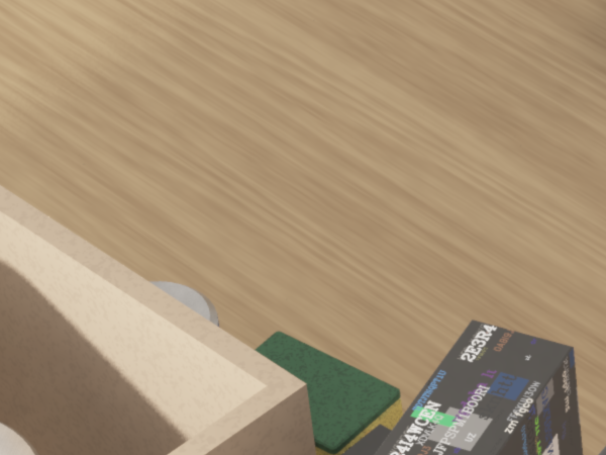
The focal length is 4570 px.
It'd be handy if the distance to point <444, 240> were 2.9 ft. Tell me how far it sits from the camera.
approx. 8.8 ft
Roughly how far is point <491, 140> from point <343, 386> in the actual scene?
approx. 0.8 ft
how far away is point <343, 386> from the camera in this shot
approx. 8.4 ft
